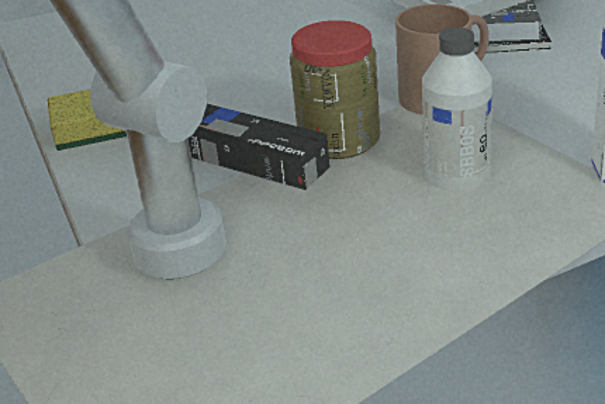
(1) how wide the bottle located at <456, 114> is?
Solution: It measures about 2.3 inches.
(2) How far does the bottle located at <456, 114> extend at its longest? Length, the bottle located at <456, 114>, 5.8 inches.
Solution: 5.8 inches end to end.
